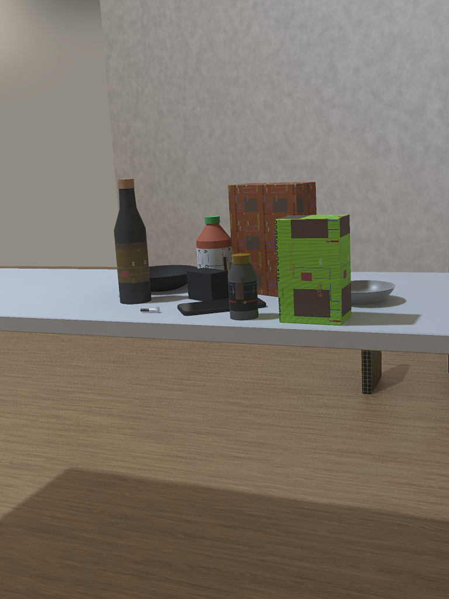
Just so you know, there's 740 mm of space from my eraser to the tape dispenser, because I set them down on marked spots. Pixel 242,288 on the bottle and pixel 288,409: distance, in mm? 1635 mm.
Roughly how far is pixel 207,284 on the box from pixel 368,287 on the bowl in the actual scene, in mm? 291 mm.
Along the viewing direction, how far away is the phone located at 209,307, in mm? 1205 mm.
